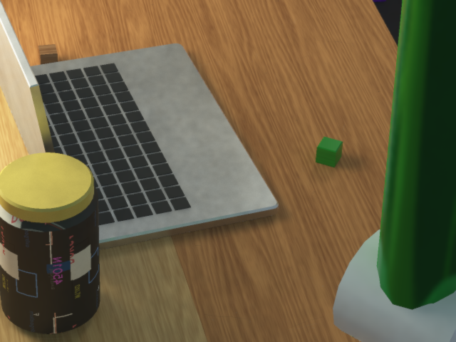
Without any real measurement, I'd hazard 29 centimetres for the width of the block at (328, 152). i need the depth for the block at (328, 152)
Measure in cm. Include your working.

True size ≈ 2.6 cm
Edge pixels: (316, 148), (340, 155)
Apparent size = sqrt((340 - 316)^2 + (155 - 148)^2) = 25 px
Focal length ≈ 1460 px
Distance from the camera = focal length * true size / apparent size = 1460 * 2.6 / 25 = 151.8 cm
